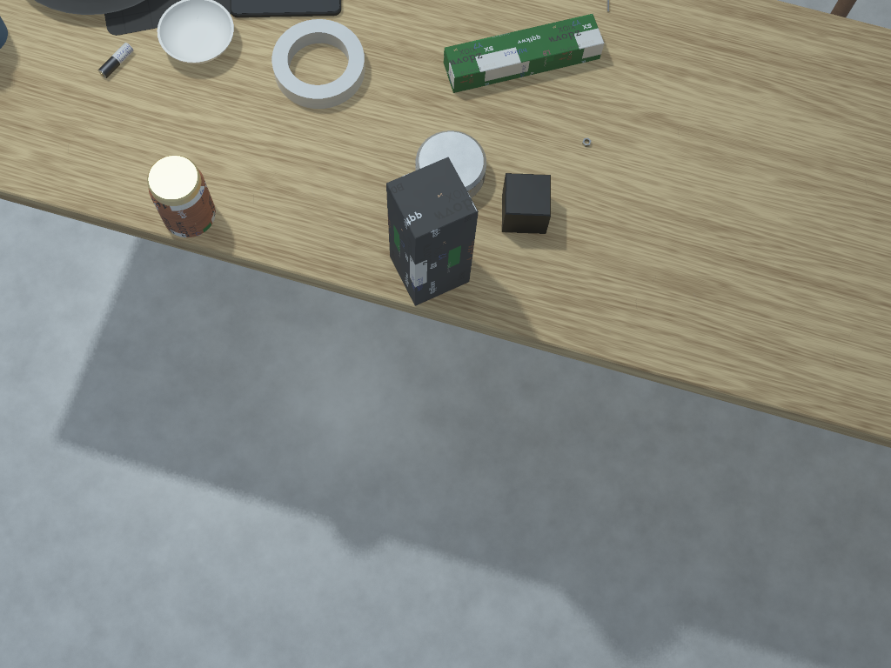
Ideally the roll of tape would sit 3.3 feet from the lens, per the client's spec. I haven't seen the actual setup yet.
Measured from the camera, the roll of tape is 4.6 feet away.
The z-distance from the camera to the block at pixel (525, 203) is 4.2 feet.
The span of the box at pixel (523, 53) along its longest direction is 0.7 feet.
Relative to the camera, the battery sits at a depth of 4.5 feet.
